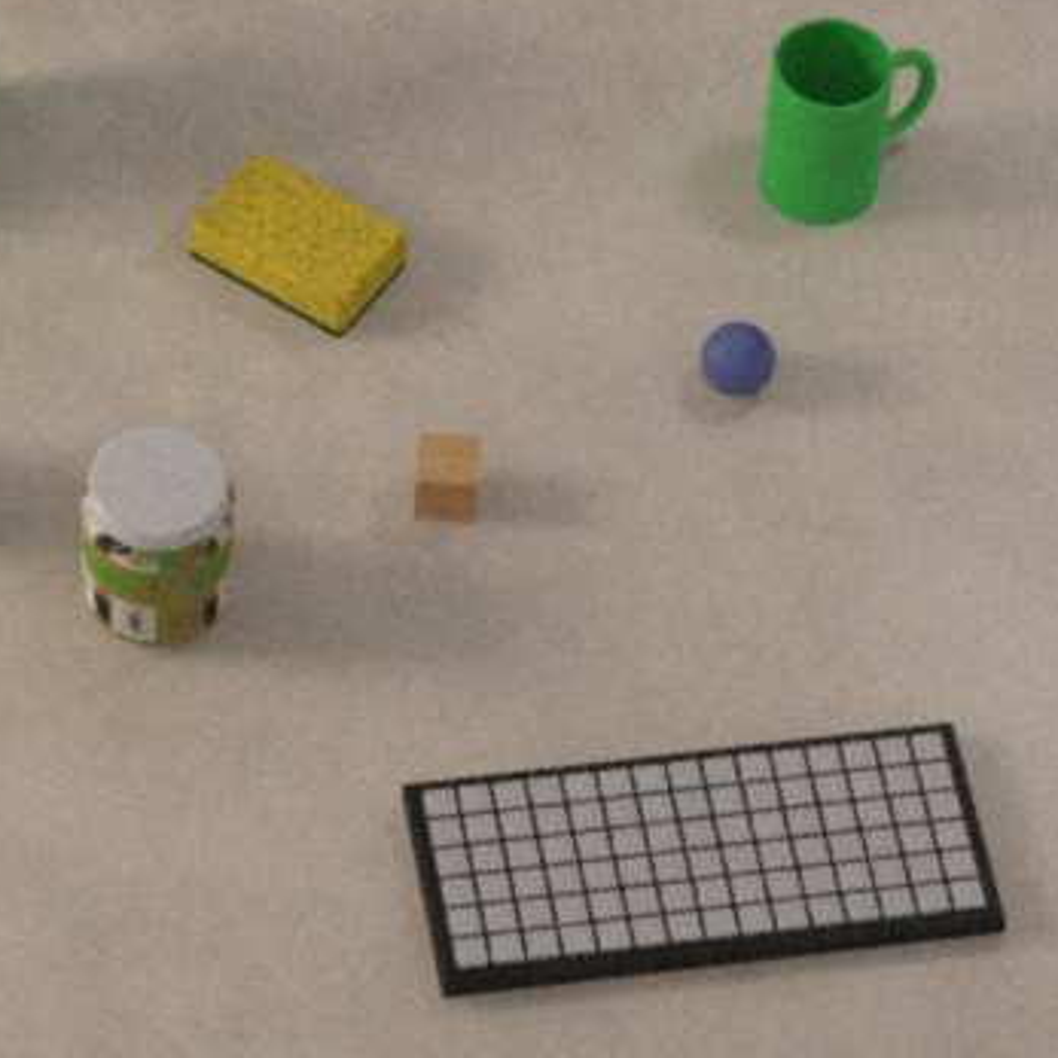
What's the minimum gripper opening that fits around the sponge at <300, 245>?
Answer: 0.08 metres
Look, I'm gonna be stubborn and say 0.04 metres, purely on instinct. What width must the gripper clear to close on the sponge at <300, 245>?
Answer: 0.08 metres
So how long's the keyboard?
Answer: 0.3 metres
